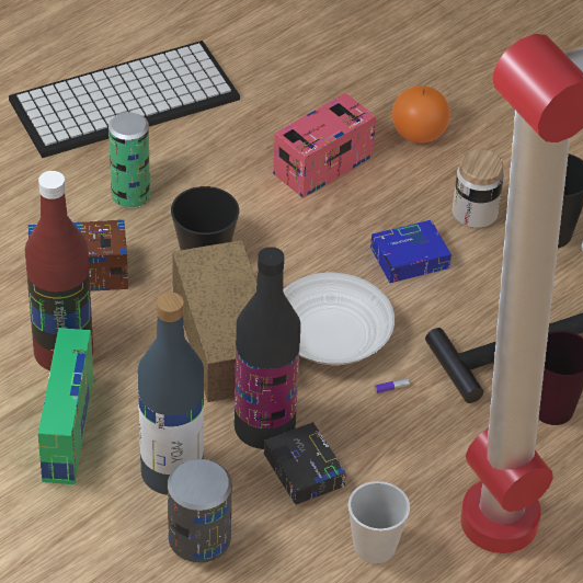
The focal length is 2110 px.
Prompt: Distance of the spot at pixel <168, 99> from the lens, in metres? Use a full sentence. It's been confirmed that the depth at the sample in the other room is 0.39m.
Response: Along the camera's viewing axis, the spot at pixel <168, 99> is 2.99m out.

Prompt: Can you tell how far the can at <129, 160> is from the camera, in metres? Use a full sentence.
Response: Seen from the camera, the can at <129, 160> lies at a depth of 2.79m.

